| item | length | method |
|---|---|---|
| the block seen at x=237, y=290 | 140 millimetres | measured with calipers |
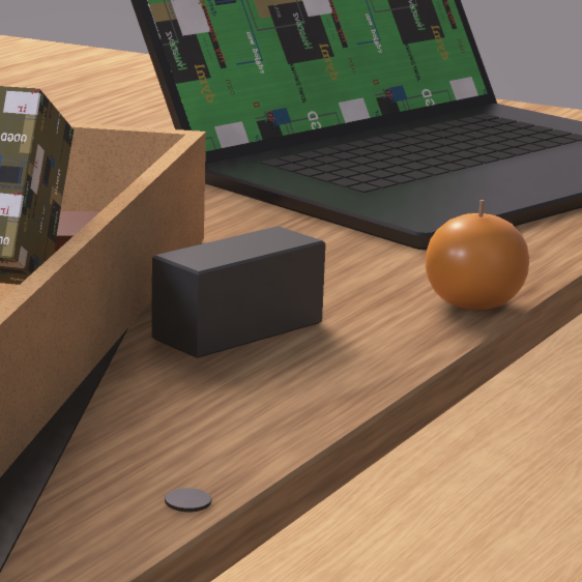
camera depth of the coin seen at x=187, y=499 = 1023 millimetres.
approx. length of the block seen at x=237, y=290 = 140 millimetres.
